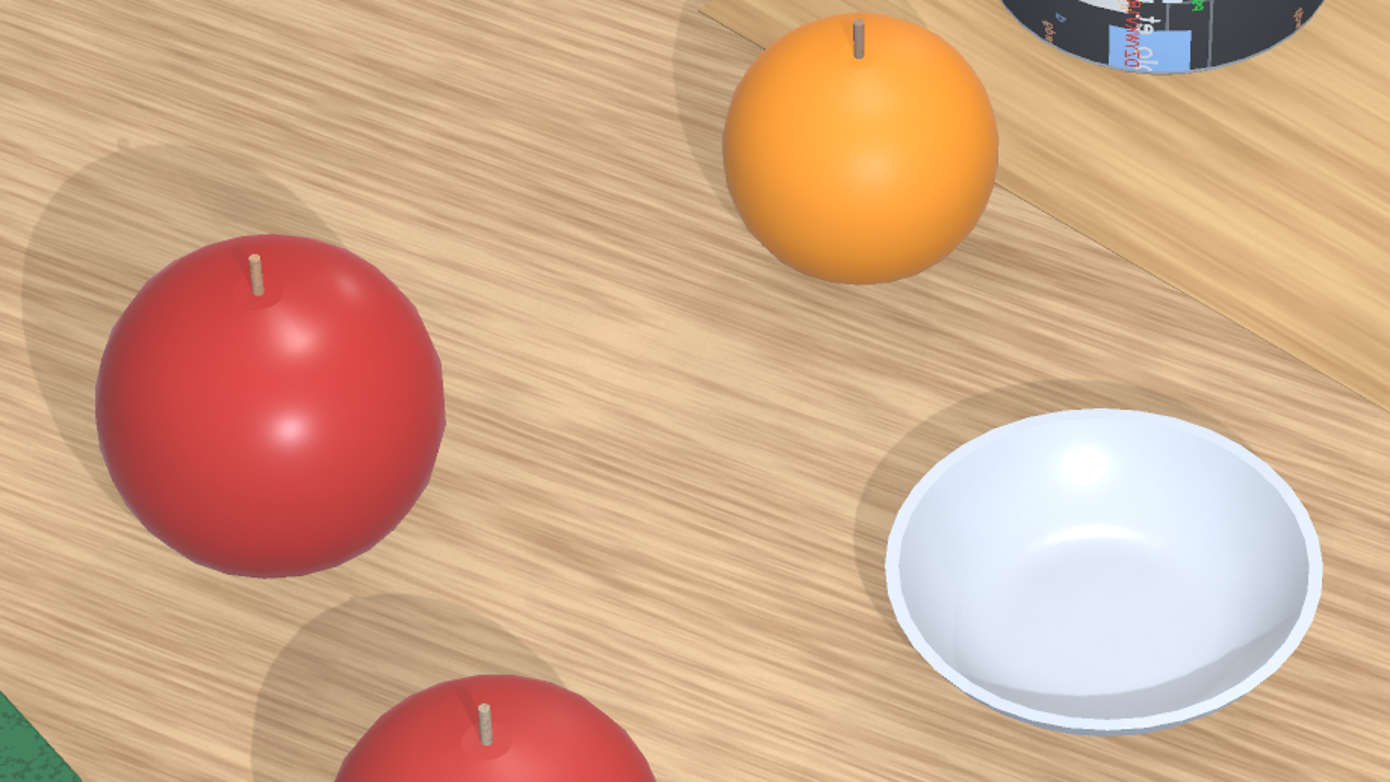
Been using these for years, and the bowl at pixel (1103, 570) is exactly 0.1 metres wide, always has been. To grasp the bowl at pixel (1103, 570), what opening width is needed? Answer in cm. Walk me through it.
Physical size = 10.0 cm (given)
So the width is 10.0 cm.
